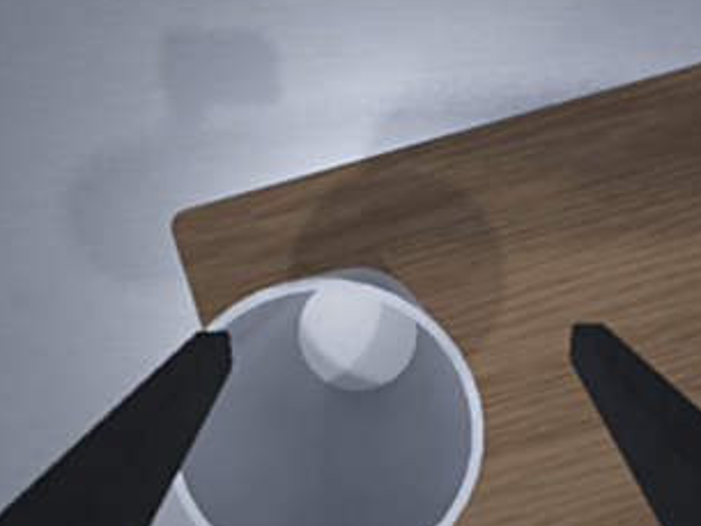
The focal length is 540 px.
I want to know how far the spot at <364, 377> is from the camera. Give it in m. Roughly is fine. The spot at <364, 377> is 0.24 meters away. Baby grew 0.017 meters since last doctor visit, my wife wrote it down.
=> 0.24 meters
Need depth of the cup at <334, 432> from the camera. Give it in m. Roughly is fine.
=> around 0.21 meters
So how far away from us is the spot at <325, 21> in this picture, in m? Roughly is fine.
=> around 0.22 meters
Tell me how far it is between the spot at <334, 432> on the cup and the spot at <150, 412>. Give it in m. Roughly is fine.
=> around 0.14 meters
